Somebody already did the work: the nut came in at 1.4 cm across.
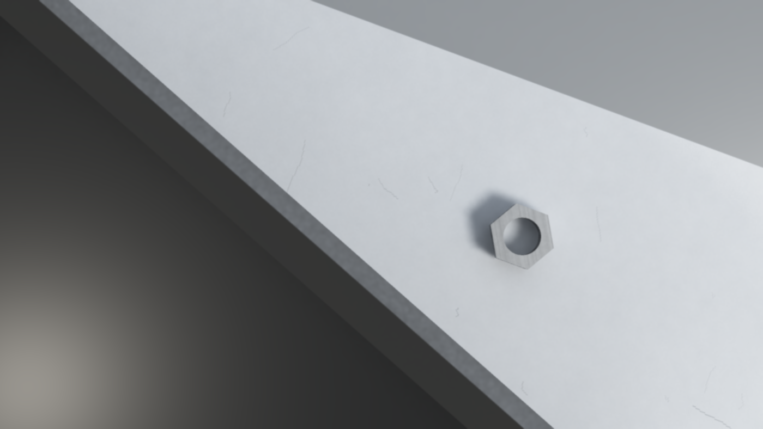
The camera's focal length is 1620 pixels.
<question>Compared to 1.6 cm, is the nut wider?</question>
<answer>no</answer>
